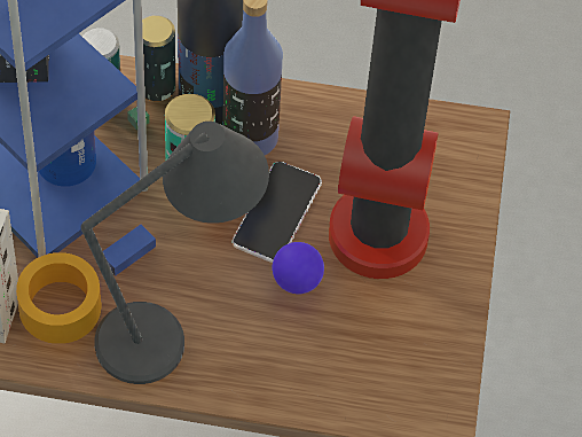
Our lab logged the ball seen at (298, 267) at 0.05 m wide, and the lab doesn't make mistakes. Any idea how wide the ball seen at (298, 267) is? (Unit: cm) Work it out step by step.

True size = 5.0 cm (as stated)
So the width is 5.0 cm.
